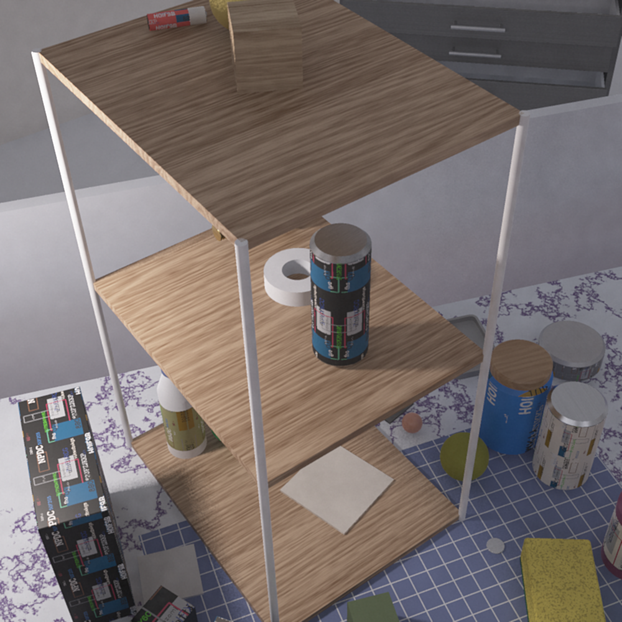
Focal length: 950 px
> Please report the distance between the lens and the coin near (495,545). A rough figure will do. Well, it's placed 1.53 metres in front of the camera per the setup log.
1.53 metres
